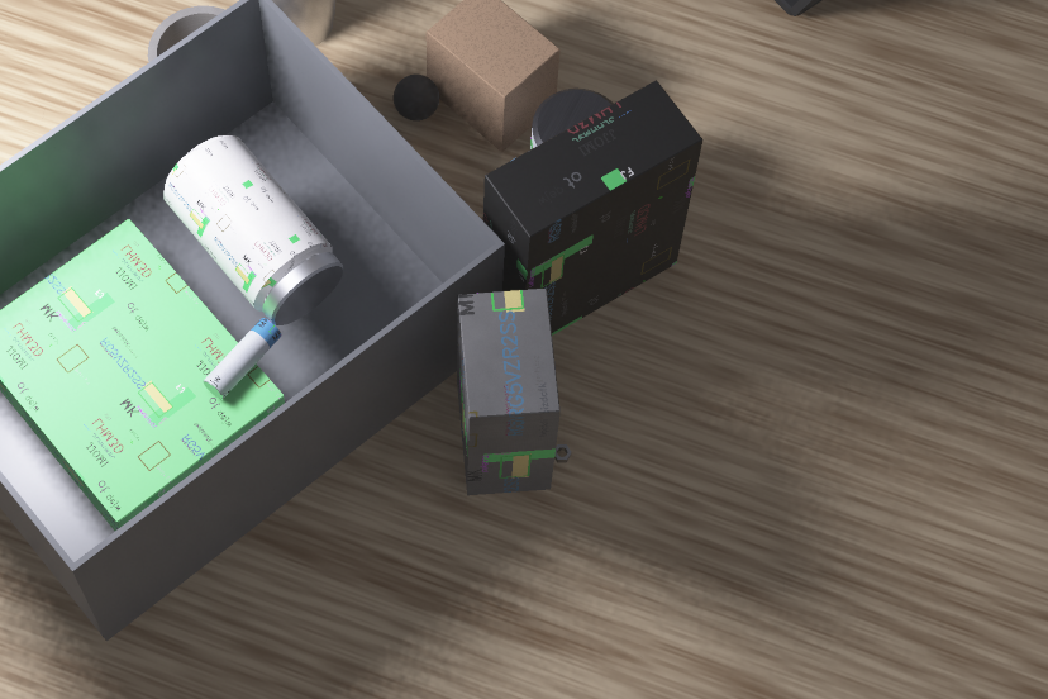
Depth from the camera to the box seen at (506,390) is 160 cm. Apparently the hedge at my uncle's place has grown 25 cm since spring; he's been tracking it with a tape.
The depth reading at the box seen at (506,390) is 160 cm.
